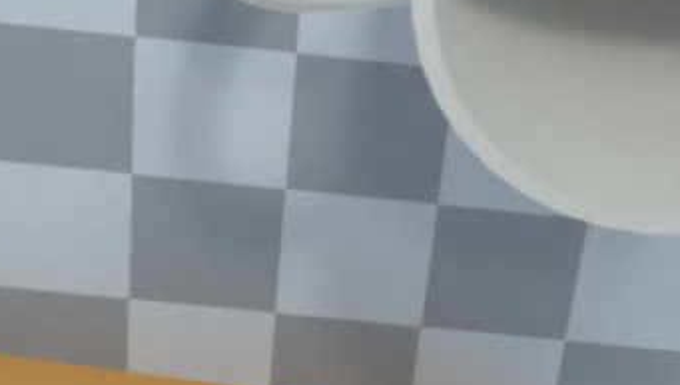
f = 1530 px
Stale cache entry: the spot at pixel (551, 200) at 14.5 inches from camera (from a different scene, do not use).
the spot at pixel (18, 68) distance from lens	12.5 inches.
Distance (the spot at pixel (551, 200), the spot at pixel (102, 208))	5.5 inches.
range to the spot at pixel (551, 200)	8.8 inches.
